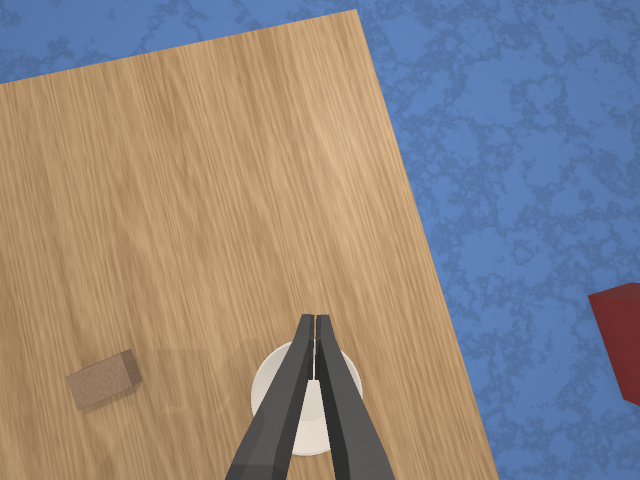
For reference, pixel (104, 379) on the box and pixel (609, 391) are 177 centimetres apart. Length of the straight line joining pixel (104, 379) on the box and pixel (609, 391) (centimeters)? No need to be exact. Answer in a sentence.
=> No need to estimate: it's 177 centimetres.
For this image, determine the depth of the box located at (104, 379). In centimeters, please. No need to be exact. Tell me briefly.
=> 36 centimetres from the camera.
